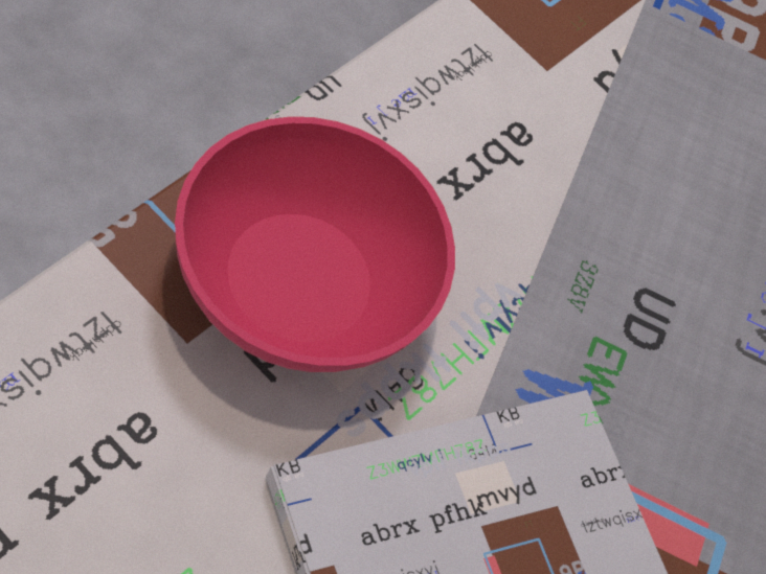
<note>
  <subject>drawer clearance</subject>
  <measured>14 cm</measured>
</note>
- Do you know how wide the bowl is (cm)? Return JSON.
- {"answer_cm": 10.3}
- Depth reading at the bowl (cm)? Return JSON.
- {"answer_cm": 56.7}
